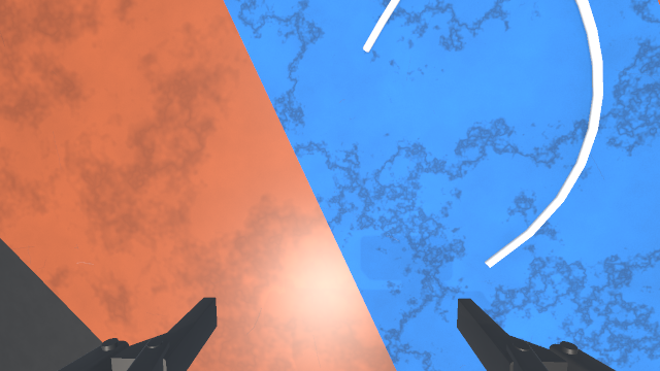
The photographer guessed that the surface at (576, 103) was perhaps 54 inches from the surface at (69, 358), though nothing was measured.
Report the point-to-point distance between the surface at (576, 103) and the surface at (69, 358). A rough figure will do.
60 inches
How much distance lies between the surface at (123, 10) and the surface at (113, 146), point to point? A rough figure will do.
4 inches
